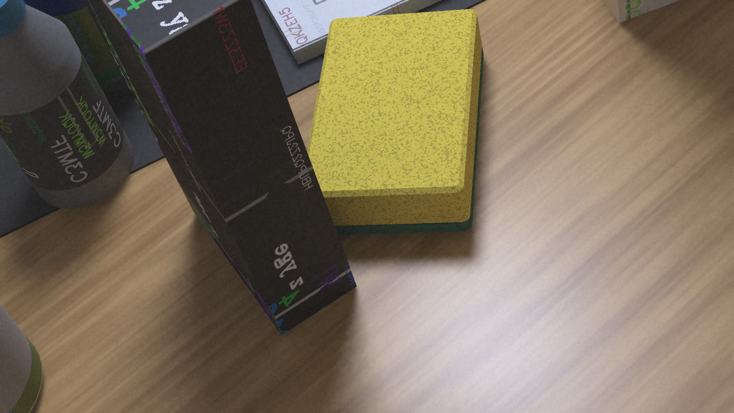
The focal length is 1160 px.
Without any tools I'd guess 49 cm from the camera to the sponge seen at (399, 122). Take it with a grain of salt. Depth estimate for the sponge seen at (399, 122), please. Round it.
About 53 cm

